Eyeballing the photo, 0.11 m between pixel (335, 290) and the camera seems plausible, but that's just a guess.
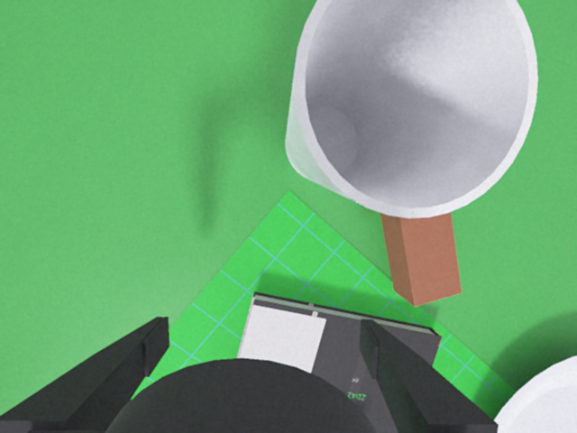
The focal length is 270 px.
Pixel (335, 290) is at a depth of 0.202 m.
